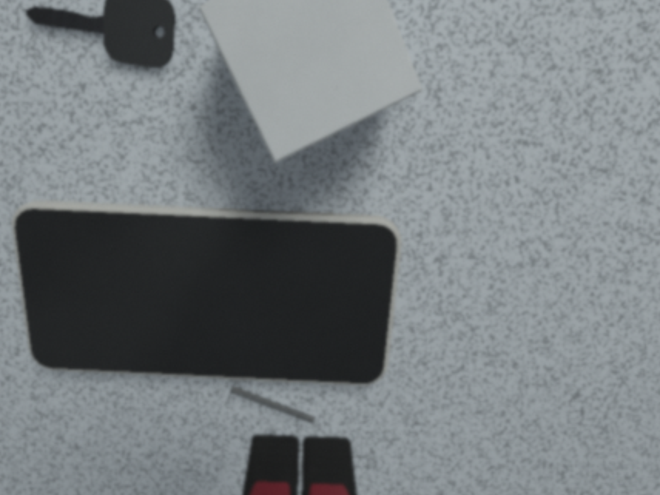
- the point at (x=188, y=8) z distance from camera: 177 mm.
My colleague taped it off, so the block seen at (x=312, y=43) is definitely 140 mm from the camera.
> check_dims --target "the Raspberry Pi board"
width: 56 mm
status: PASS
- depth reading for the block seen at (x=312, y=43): 140 mm.
